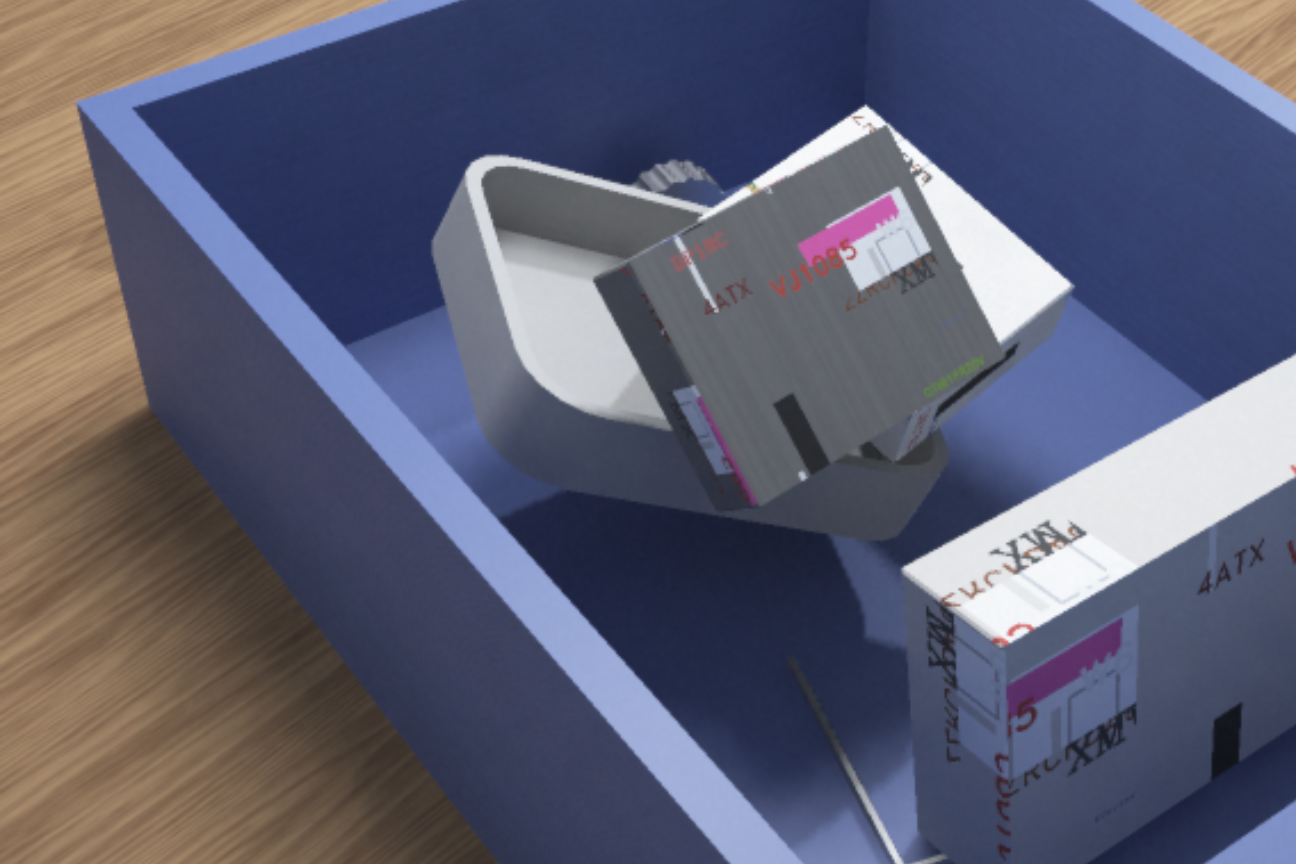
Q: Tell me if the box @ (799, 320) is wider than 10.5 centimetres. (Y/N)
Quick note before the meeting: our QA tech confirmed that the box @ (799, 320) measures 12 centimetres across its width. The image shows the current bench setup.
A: Y.
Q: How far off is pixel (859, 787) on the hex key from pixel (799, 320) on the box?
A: A straight line from pixel (799, 320) on the box to pixel (859, 787) on the hex key would be 18.2 centimetres long.
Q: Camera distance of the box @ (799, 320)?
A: The range from the camera to the box @ (799, 320) is 73.6 centimetres.
